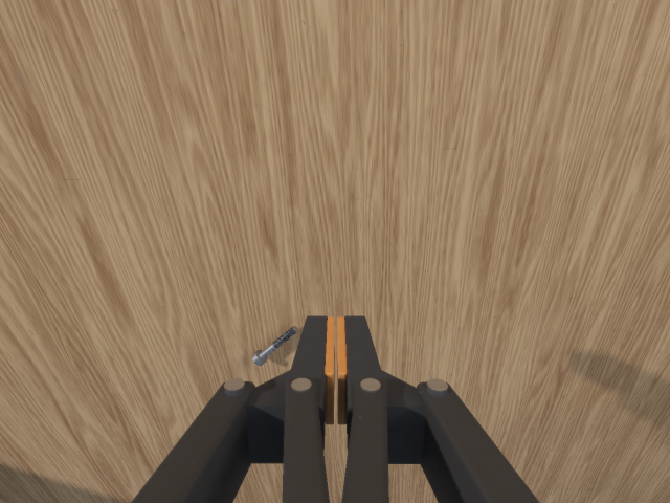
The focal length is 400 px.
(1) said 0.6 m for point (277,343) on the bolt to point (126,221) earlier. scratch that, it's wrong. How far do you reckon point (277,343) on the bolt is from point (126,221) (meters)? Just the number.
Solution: 0.113
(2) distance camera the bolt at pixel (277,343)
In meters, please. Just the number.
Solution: 0.252
